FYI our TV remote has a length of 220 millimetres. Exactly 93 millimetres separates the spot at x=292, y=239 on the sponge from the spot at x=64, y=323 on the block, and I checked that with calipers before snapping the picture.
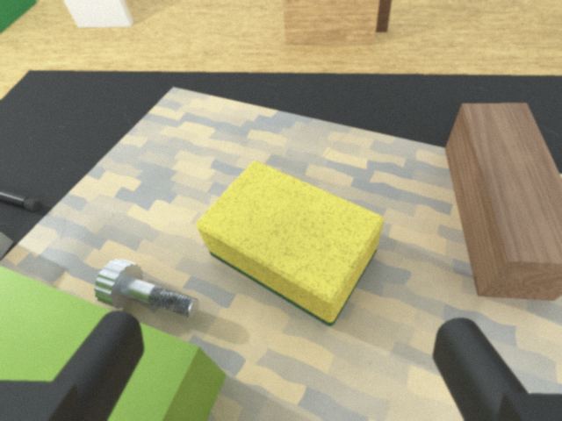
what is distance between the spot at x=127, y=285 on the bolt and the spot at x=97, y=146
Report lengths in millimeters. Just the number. 132
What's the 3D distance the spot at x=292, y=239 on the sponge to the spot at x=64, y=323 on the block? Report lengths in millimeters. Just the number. 93
